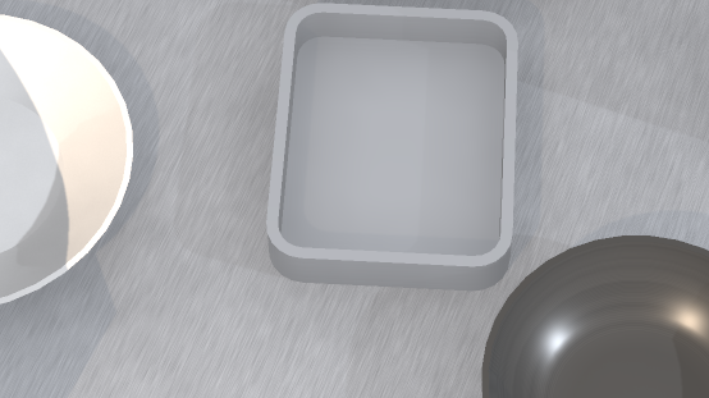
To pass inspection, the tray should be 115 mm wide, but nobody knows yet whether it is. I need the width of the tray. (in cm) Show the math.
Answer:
Depth ≈ 105.6 cm
Edge pixels: (274, 141), (513, 152)
Size in the image = √((513 - 274)² + (152 - 141)²) = 239 px
Focal length ≈ 2260 px
Physical size = depth · size in the image / focal length = 105.6 · 239 / 2260 = 11.2 cm
